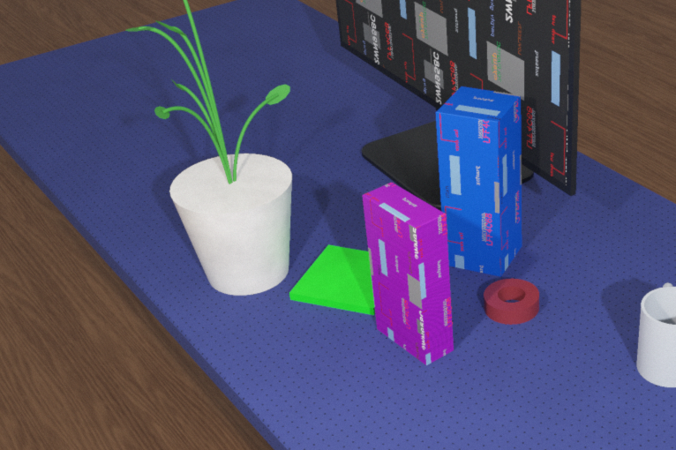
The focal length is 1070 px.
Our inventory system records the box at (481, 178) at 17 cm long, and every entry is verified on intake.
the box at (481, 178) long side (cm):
17
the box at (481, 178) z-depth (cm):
95.5
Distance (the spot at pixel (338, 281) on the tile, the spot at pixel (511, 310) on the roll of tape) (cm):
17.2
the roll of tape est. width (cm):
4.9
